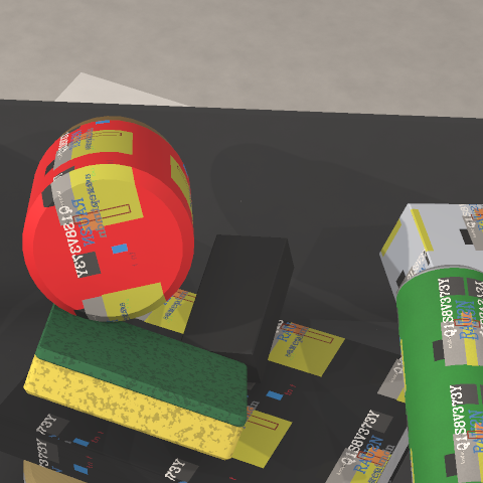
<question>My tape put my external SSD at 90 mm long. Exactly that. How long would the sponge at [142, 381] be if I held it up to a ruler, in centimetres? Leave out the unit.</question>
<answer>10.8</answer>
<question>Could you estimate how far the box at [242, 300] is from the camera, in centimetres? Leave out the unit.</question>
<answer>79.7</answer>
